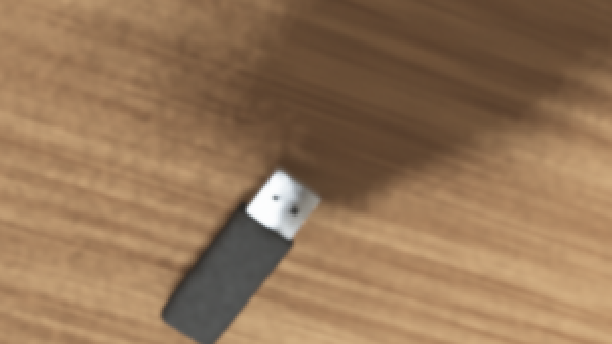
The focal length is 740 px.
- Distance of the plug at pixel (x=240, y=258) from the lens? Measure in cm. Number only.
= 17
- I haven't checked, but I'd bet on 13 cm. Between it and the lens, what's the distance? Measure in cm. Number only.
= 17
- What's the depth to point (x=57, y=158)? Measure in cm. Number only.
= 17
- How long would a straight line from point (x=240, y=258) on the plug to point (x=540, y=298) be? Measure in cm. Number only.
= 7
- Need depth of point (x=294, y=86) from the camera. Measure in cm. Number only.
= 16
